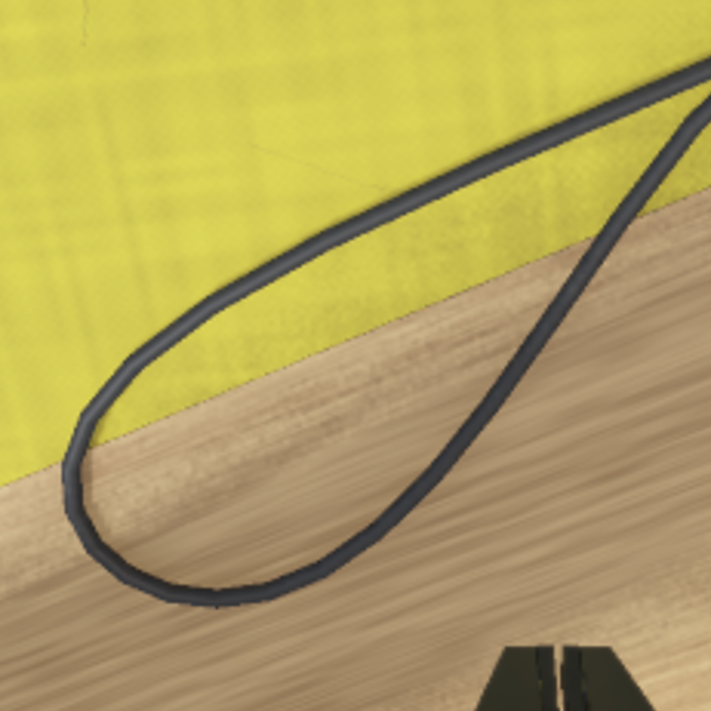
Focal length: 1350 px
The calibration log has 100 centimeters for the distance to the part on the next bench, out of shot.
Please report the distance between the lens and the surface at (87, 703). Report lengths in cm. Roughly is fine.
around 32 centimeters
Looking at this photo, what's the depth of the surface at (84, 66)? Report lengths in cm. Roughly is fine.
around 25 centimeters
